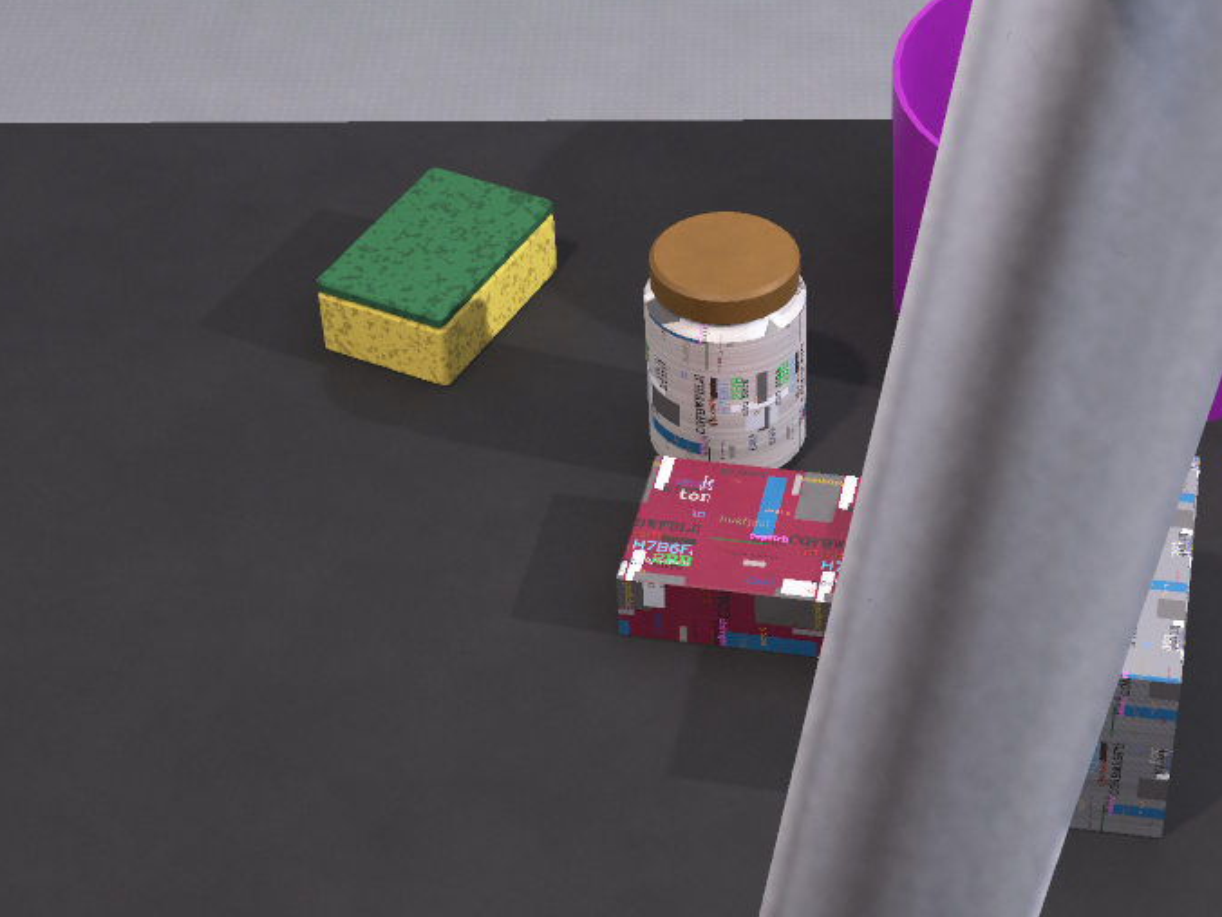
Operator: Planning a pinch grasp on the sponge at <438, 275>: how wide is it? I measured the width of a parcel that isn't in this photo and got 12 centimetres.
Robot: about 7.3 centimetres
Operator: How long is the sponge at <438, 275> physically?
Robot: about 10.6 centimetres
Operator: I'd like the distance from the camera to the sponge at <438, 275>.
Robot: about 124.7 centimetres
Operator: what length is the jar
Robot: about 10.1 centimetres
